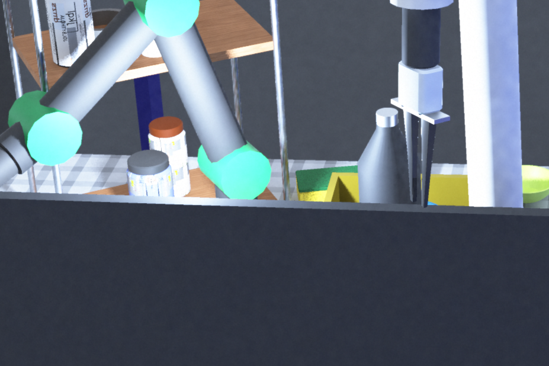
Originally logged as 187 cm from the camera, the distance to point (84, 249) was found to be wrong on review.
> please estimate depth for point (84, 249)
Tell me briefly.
227 cm from the camera.
